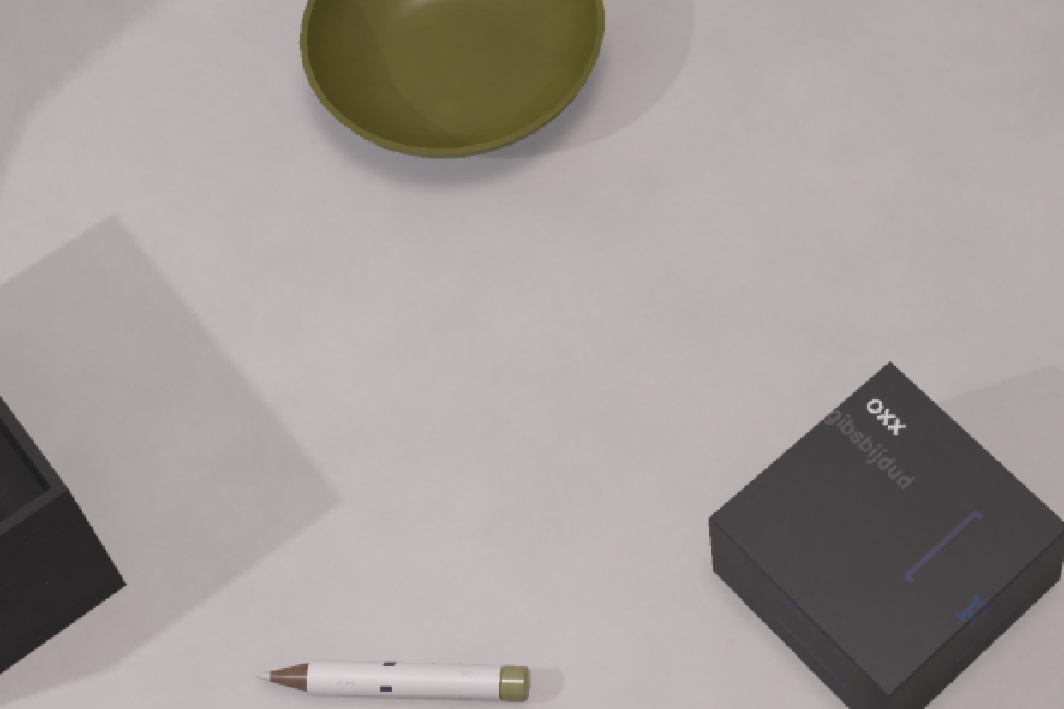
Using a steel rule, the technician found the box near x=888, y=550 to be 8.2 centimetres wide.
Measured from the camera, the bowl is 86.3 centimetres away.
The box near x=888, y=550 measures 8.2 centimetres across.
